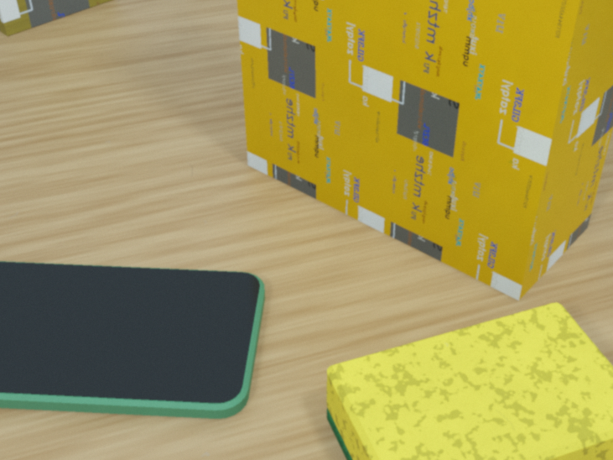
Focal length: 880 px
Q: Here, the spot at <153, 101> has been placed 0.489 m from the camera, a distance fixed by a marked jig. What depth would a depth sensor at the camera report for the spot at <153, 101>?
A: 0.489 m
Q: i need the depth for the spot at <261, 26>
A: approximately 0.384 m
